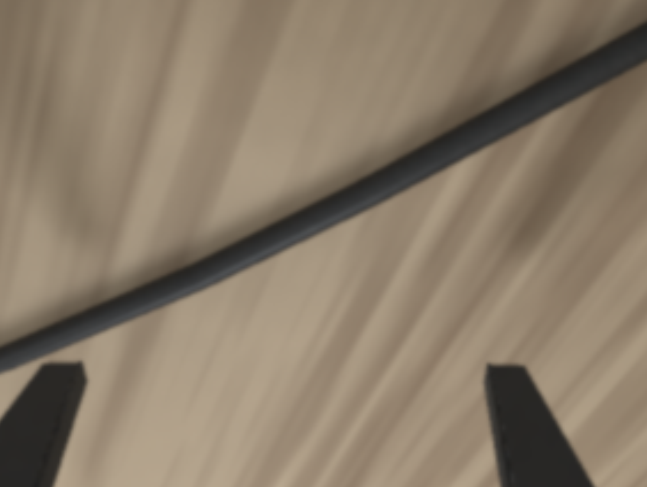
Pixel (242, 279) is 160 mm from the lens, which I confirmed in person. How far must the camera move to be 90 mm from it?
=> 70 mm
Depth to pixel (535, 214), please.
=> about 148 mm
